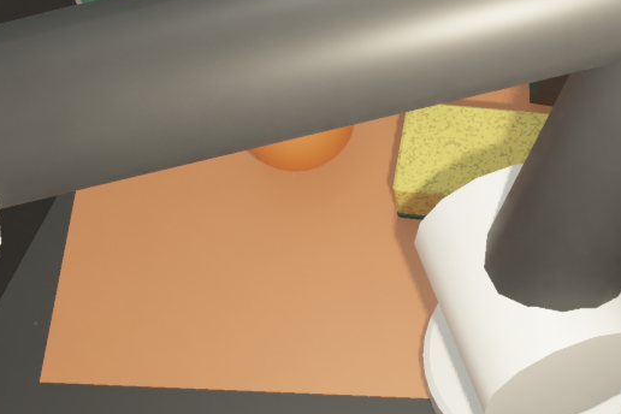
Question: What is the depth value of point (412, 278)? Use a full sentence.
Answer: The depth of point (412, 278) is 41.9 in.

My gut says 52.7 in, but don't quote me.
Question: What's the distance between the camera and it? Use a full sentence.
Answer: The camera is separated from point (412, 278) by 41.9 in.

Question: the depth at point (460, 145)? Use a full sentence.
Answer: Along the camera's viewing axis, point (460, 145) is 41.8 in out.

